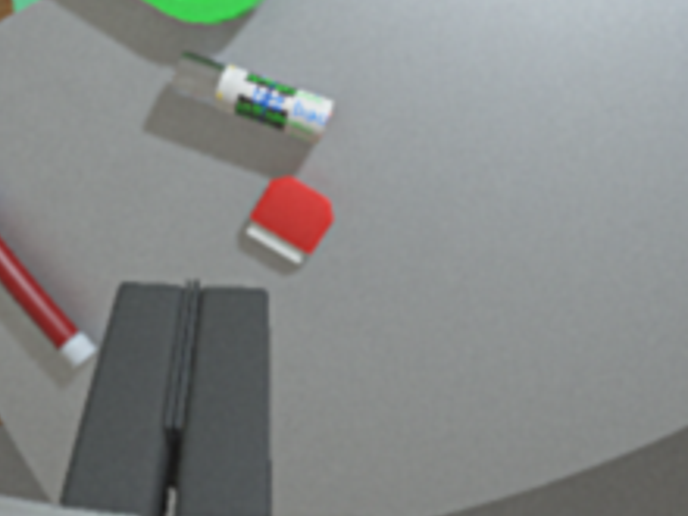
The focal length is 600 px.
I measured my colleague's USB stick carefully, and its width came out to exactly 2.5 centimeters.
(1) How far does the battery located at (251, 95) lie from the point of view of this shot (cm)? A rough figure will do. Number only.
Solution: 23
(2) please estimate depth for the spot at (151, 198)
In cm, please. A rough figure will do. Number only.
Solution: 26
